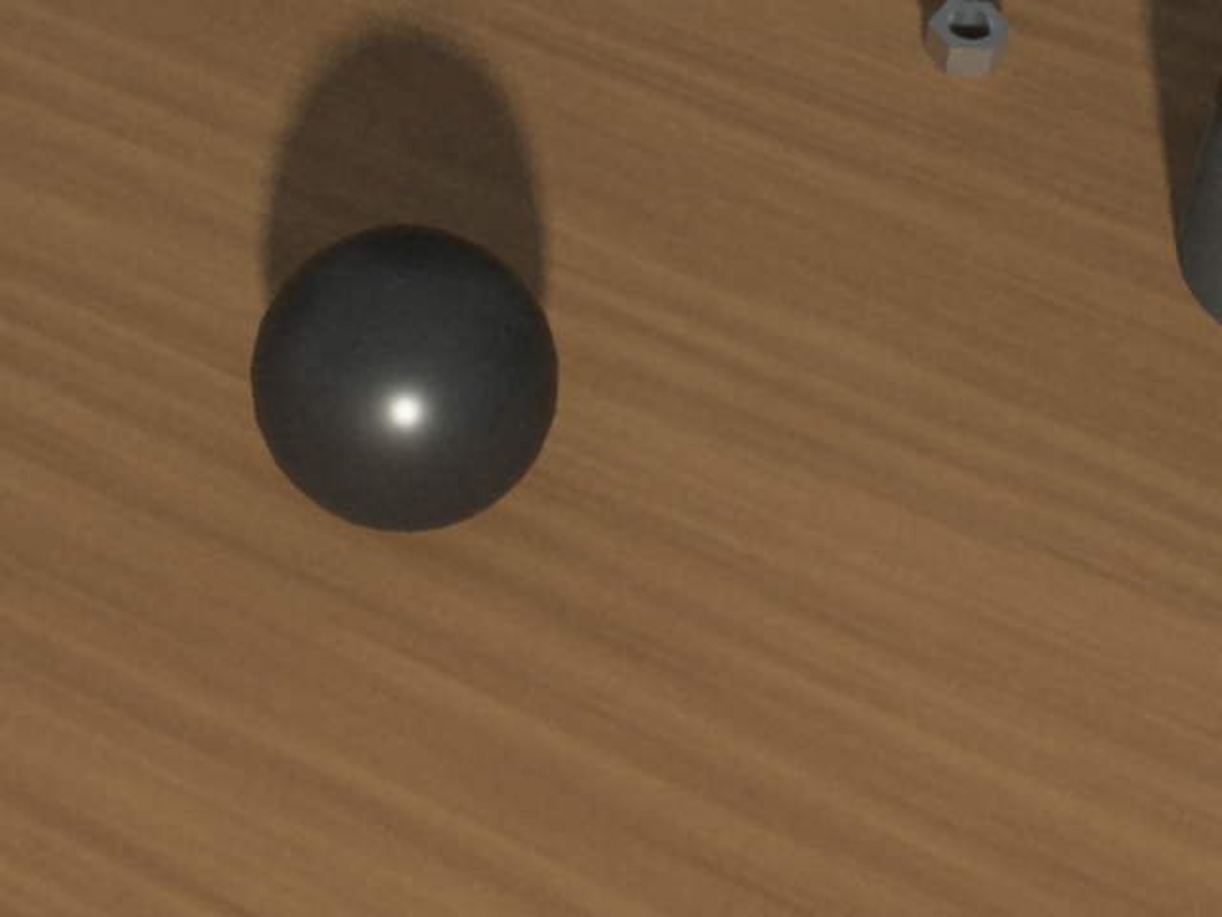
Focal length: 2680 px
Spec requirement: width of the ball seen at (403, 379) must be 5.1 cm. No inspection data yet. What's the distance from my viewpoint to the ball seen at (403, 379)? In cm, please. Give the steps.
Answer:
True span ≈ 5.6 cm
Edge pixels: (295, 487), (513, 269)
Span in pixels = √((513 - 295)² + (487 - 269)²) = 308 px
Depth = focal length × true span / span in pixels = 2680 × 5.6 / 308 = 48.7 cm
